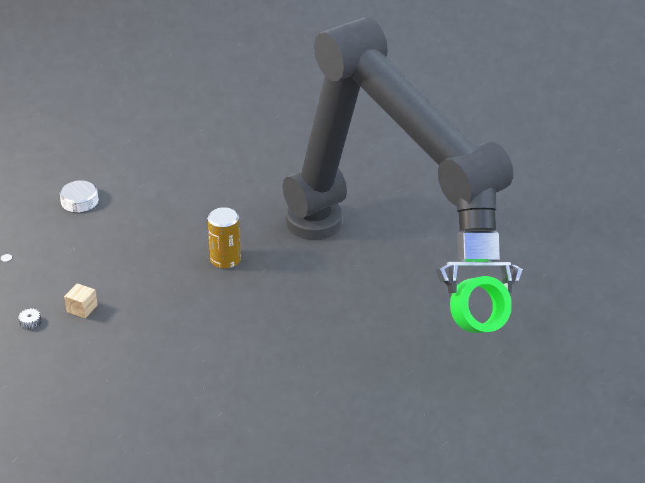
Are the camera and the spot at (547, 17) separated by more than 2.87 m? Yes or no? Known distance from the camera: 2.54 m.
No
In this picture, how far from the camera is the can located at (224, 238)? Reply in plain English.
1.86 m from the camera.
